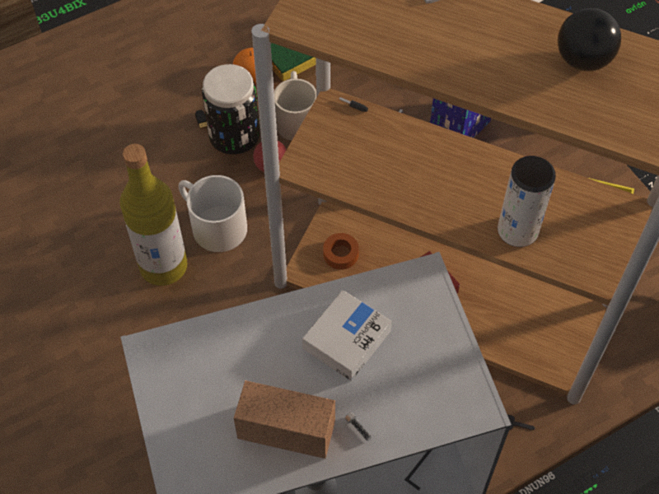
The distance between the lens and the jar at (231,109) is 1.75m.
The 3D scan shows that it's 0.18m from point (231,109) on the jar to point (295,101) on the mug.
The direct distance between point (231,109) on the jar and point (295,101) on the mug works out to 0.18m.
